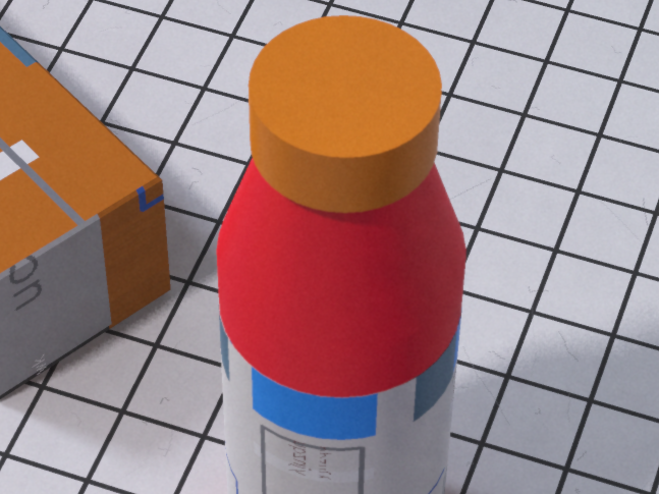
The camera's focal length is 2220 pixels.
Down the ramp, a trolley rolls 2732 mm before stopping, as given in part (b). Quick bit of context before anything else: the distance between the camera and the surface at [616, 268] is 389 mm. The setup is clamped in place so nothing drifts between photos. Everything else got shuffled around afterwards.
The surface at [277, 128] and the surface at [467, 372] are 117 mm apart.
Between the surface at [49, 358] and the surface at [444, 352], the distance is 95 mm.
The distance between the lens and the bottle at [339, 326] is 284 mm.
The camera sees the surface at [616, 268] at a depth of 389 mm.
